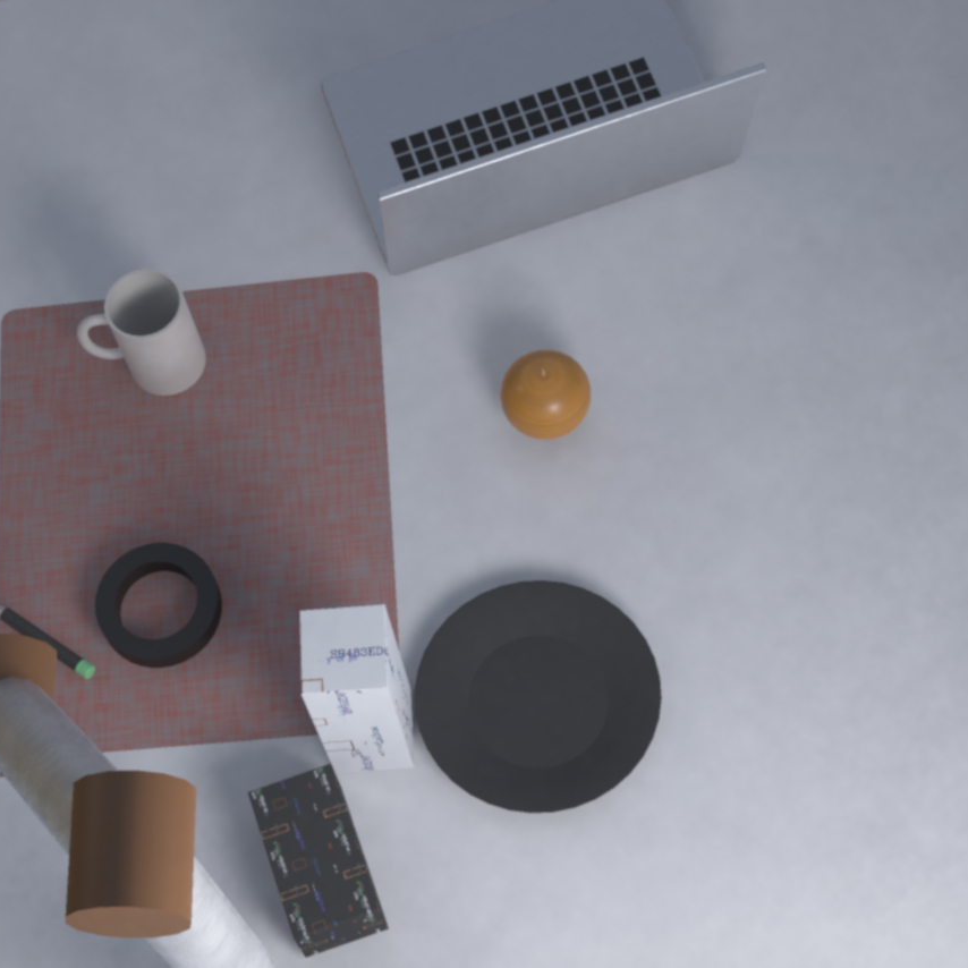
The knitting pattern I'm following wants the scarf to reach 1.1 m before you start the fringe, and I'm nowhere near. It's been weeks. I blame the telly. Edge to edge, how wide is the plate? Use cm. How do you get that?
Depth ≈ 199.7 cm
Edges: (415, 697), (661, 697)
Span in pixels = 661 - 415 = 246 px
Focal length ≈ 2300 px
Actual span = depth × span in pixels / focal length = 199.7 × 246 / 2300 = 21.4 cm
